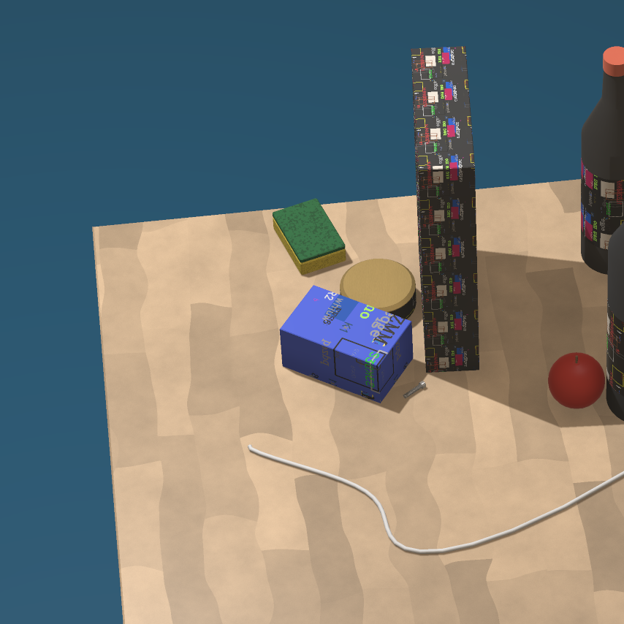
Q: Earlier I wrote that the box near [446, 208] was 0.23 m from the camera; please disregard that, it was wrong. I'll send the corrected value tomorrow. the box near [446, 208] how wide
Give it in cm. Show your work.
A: Distance from the camera ≈ 410.7 cm
Edge pixels: (417, 210), (475, 208)
Apparent size = √((475 − 417)² + (210 − 208)²) = 58 px
Focal length ≈ 3880 px
Real size = distance from the camera × apparent size / focal length = 410.7 × 58 / 3880 = 6.1 cm
